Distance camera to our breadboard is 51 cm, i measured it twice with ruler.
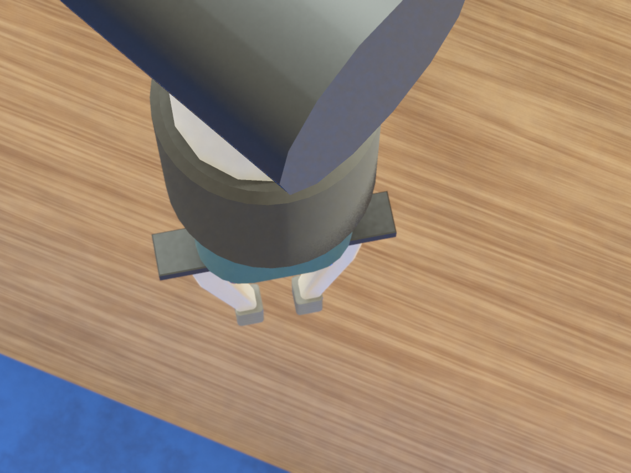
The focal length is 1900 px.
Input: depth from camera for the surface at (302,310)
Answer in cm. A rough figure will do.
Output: 76
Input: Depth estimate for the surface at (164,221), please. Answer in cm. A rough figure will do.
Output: 110
